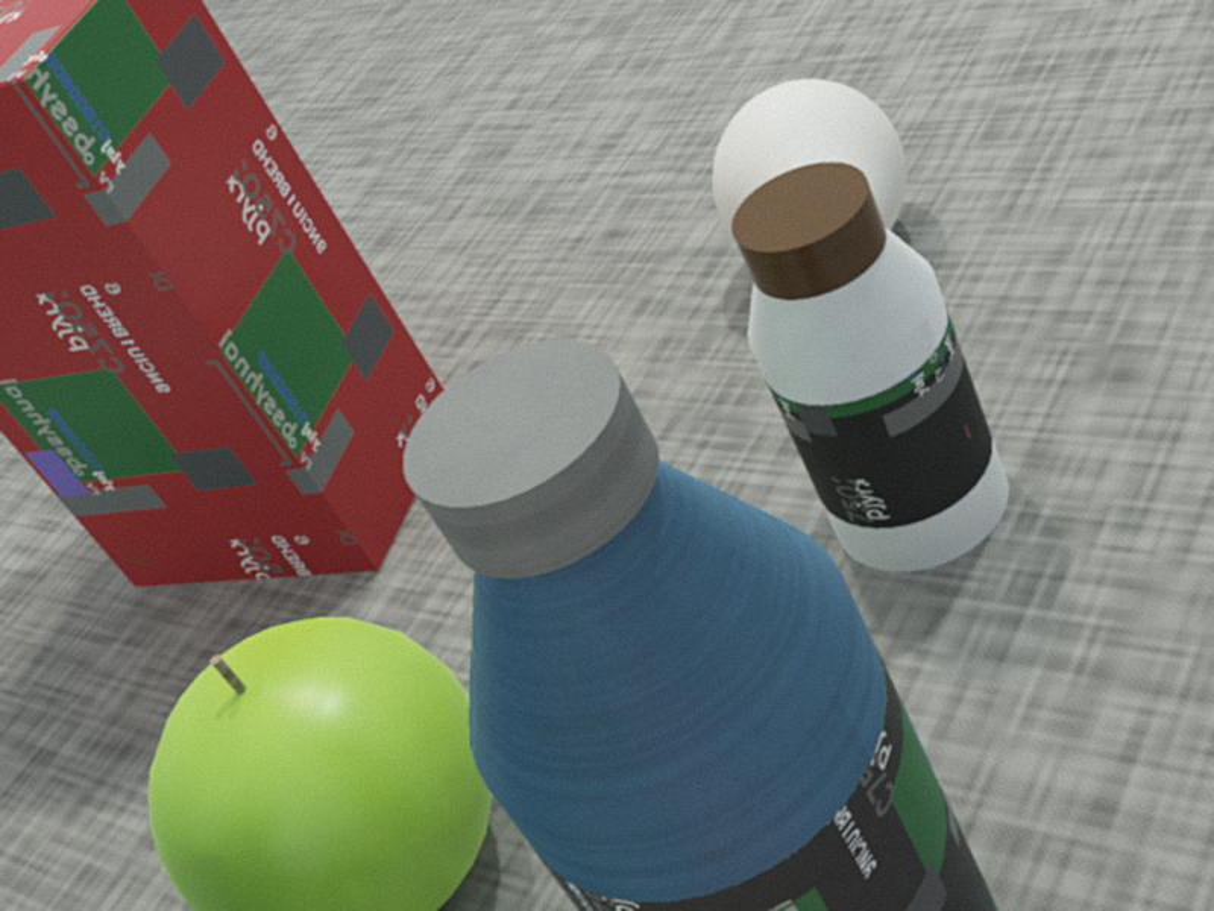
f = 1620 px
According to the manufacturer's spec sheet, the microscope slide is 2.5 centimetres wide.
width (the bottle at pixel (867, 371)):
4.1 centimetres
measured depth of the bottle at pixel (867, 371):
34 centimetres
